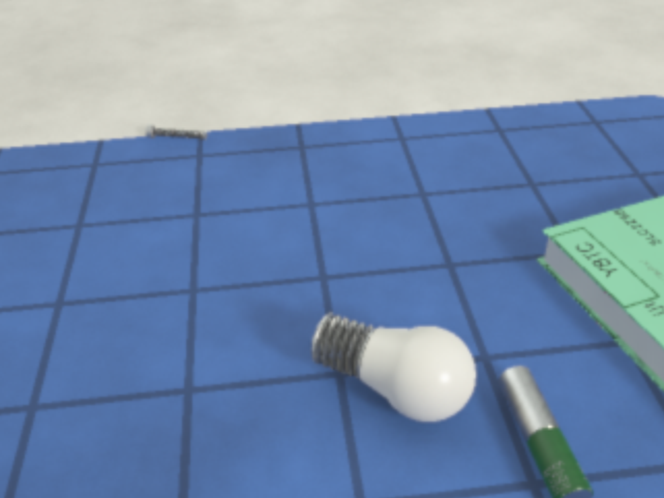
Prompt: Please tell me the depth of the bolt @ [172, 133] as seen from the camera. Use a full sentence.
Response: Measured from the camera, the bolt @ [172, 133] is 0.35 meters away.

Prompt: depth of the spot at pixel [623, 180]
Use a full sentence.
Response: The camera depth at the spot at pixel [623, 180] is 0.313 meters.

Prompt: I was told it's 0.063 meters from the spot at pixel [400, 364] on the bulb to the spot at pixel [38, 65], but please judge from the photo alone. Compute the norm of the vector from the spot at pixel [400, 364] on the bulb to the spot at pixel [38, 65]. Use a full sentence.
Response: The direct distance between the spot at pixel [400, 364] on the bulb and the spot at pixel [38, 65] works out to 0.329 meters.

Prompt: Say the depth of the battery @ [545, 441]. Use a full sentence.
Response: The battery @ [545, 441] sits 0.195 meters from the camera.

